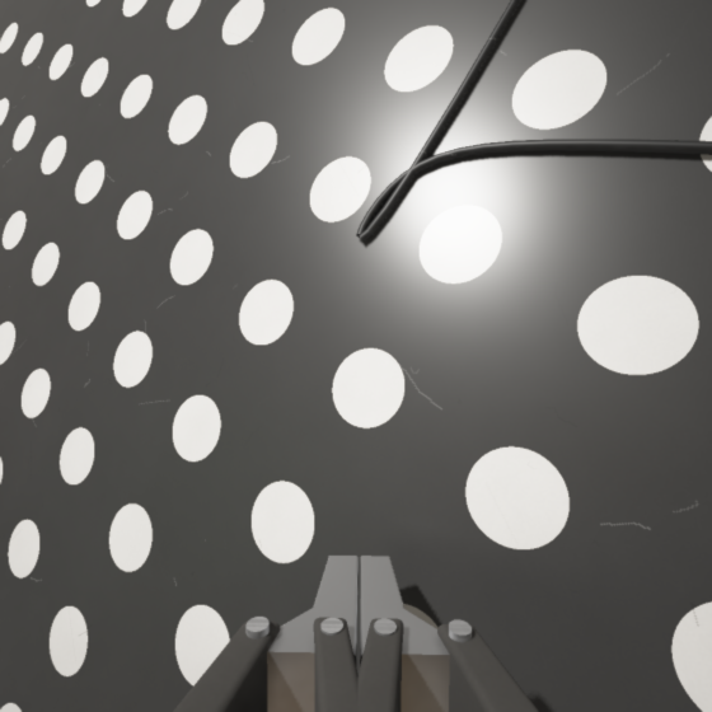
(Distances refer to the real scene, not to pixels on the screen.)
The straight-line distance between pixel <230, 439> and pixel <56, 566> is 11.8 centimeters.
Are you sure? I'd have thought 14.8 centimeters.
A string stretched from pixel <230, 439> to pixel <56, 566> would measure 11.8 centimeters.
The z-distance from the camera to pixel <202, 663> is 15.8 centimeters.
